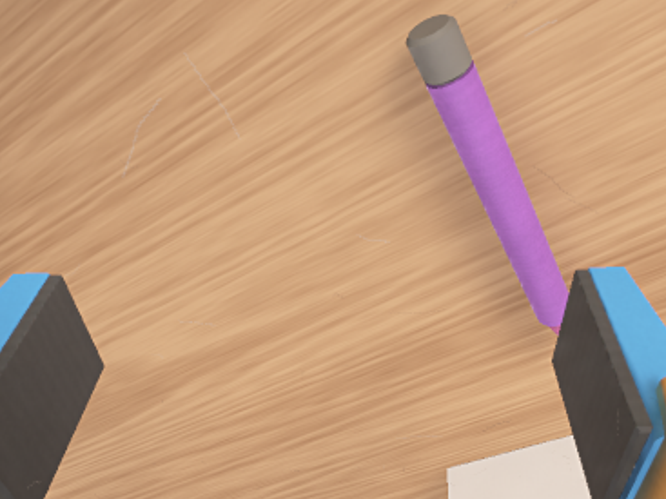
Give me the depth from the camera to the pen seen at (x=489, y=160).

4.8 inches, roughly.

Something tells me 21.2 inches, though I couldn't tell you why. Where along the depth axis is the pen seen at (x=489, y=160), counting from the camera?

I'd say 4.8 inches.

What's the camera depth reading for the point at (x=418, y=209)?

That's 5.8 inches.

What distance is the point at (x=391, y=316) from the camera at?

Depth: 6.9 inches.

